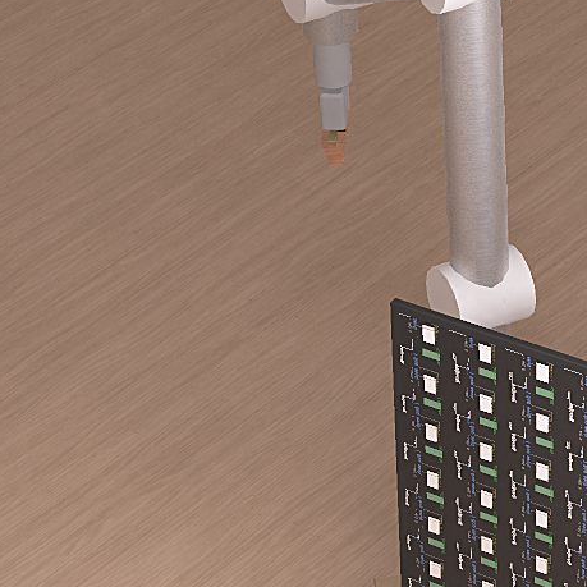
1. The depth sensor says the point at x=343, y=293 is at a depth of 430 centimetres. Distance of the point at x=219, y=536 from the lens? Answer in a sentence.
That's 385 centimetres.
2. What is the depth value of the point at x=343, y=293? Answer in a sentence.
That's 430 centimetres.
